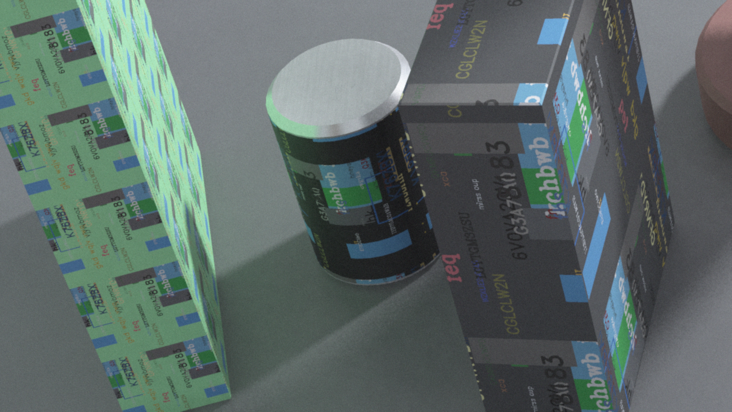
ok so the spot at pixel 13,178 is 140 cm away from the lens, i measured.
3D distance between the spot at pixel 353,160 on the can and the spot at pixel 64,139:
16.5 cm
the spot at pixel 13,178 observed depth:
140 cm
